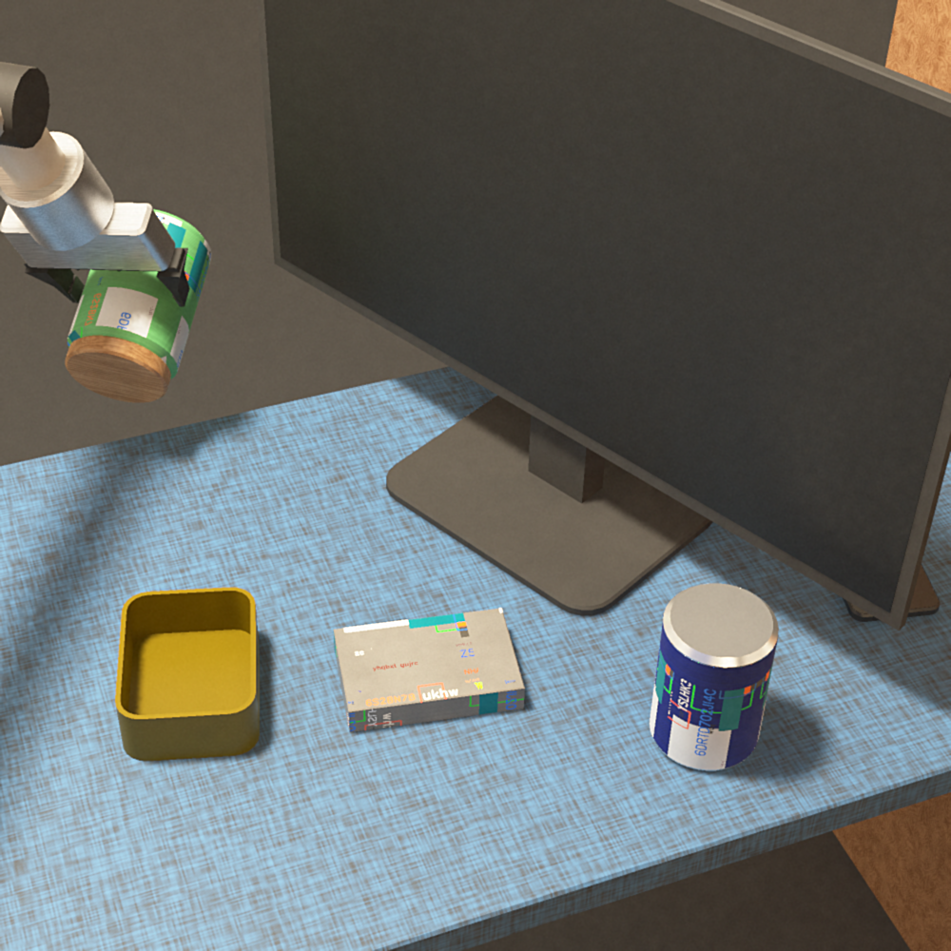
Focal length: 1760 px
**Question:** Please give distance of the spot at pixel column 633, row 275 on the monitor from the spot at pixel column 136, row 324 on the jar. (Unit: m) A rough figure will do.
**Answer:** About 0.39 m

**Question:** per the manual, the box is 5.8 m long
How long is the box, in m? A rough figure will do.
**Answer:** It looks closer to 0.12 m, so I'd double-check that 5.8 m.

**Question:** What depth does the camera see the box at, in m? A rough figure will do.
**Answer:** About 1.21 m

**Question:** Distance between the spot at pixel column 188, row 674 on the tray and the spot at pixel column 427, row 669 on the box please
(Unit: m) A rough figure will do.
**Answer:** About 0.17 m

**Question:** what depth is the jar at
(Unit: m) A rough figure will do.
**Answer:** About 1.32 m

